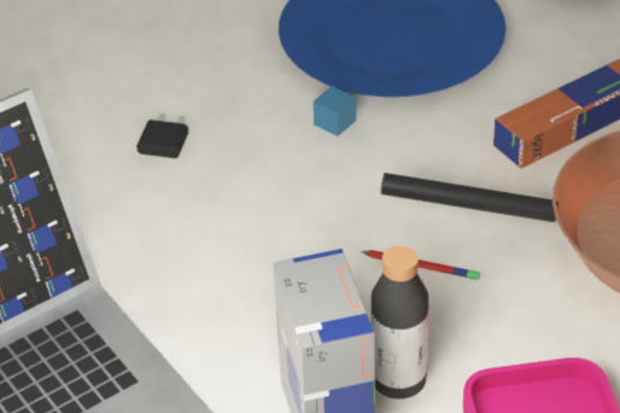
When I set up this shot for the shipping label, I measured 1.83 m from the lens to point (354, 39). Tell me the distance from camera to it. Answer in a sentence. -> It's 1.83 m away.
